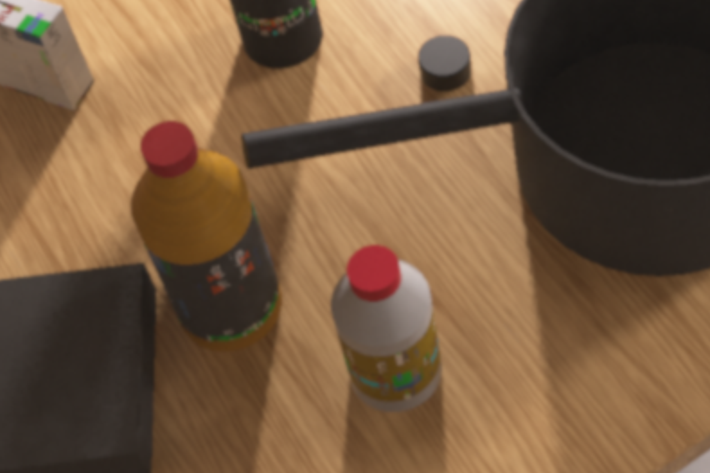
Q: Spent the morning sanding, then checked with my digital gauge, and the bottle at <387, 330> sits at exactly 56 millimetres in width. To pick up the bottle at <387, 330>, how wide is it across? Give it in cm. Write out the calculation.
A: Real span ≈ 5.6 cm, as given
Answer: 5.6 cm
